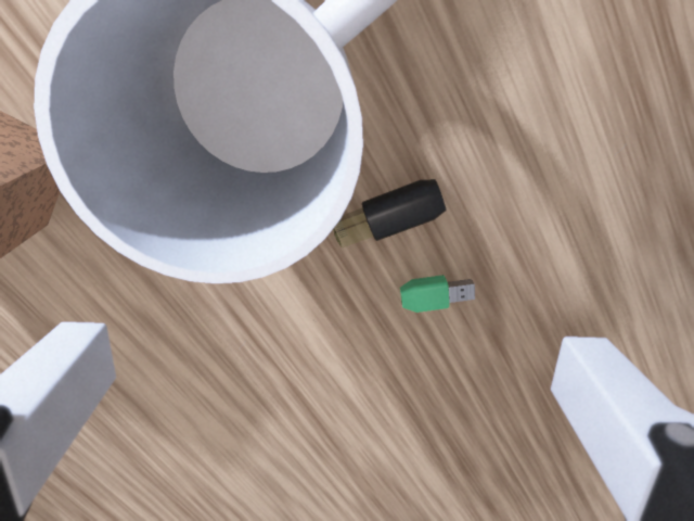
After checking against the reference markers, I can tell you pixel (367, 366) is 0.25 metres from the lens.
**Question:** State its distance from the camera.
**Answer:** That's 0.25 metres.

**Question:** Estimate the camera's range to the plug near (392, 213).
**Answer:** Depth: 0.201 metres.

